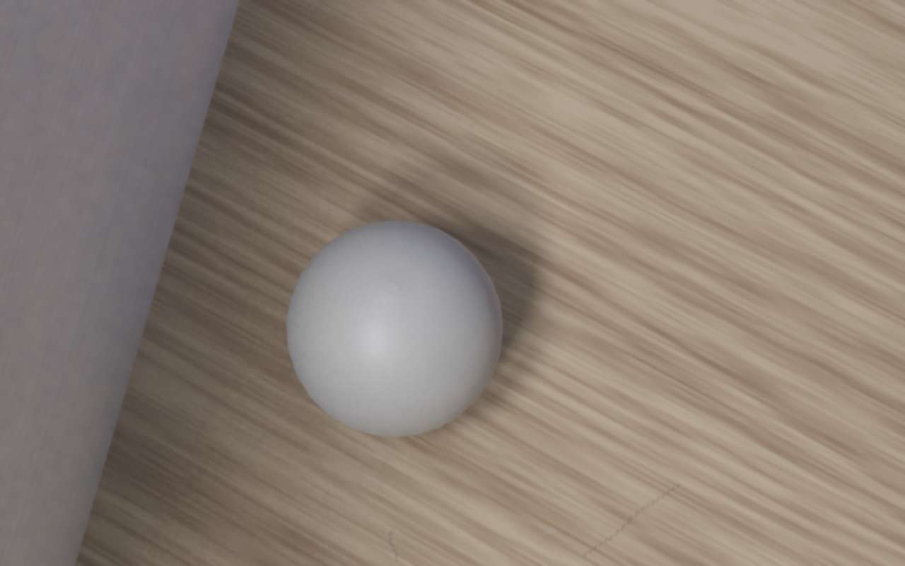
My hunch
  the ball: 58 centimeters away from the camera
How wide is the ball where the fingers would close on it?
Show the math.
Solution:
Distance from the camera ≈ 51.5 cm
Endpoints: (318, 252), (470, 404)
Size in pixels = √((470 - 318)² + (404 - 252)²) = 215 px
Focal length ≈ 2000 px
Real size = distance from the camera · size in pixels / focal length = 51.5 · 215 / 2000 = 5.5 cm
